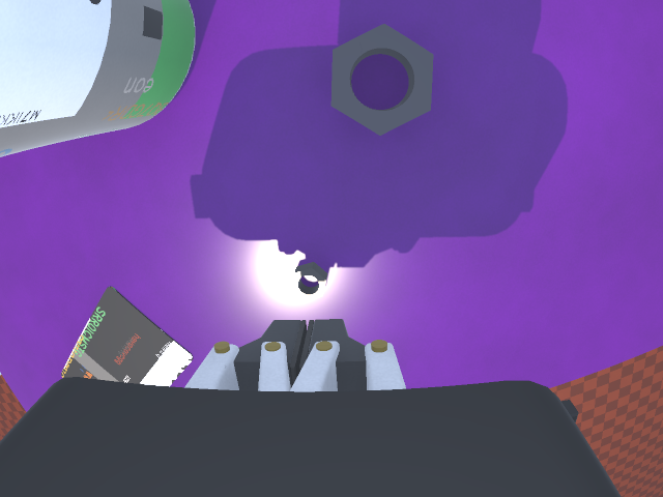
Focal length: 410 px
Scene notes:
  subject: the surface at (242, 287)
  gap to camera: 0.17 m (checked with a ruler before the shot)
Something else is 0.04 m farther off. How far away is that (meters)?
0.21 m
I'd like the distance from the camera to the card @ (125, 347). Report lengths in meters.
0.187 m
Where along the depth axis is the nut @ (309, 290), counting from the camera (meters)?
0.165 m
